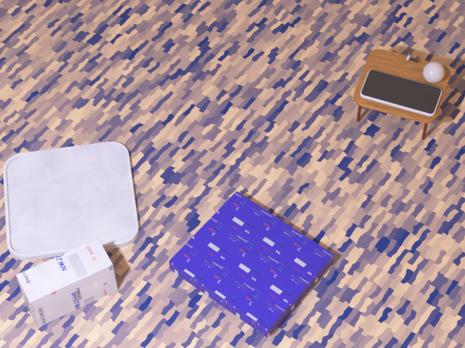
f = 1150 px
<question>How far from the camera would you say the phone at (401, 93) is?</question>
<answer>2.31 metres</answer>
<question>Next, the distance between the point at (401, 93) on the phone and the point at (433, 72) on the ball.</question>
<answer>0.08 metres</answer>
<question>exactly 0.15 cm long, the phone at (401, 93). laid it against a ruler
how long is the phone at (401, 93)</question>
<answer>0.15 cm can't be right. It looks like about 0.15 metres.</answer>
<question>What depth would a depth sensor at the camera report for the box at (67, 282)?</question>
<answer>2.05 metres</answer>
